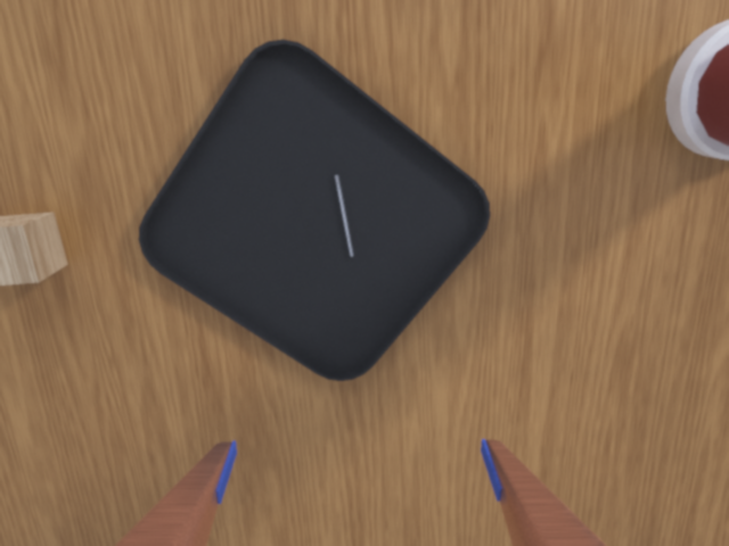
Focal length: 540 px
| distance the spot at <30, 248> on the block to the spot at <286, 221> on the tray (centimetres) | 16.6 |
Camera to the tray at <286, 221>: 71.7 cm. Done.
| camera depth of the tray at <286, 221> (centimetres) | 71.7 |
